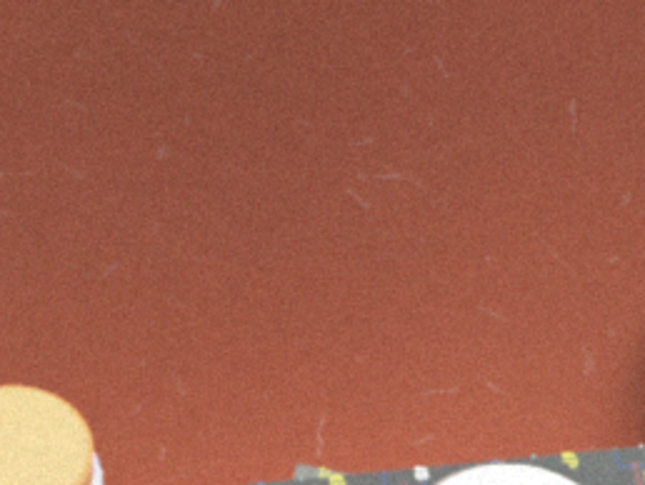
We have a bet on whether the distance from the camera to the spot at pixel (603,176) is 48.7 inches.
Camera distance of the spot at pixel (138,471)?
44.7 inches.
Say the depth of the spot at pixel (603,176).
It's about 49 inches away.
